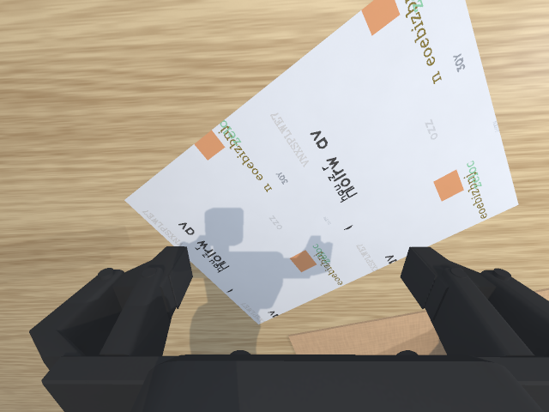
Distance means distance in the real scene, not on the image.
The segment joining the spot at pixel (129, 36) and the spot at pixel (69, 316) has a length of 0.18 metres.
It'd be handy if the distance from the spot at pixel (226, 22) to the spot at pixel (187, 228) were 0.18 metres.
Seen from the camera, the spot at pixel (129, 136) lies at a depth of 0.19 metres.
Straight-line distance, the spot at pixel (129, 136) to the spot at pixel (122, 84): 0.04 metres.
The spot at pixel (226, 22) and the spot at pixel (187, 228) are 0.17 metres apart.
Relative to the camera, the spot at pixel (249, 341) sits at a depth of 0.3 metres.
